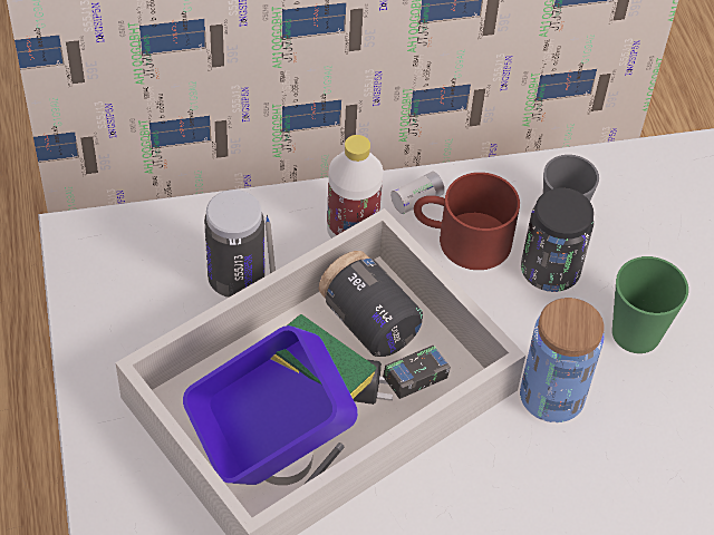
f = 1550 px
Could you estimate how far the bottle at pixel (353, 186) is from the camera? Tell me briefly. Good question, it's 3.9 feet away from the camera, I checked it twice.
You said it's 3.9 feet.
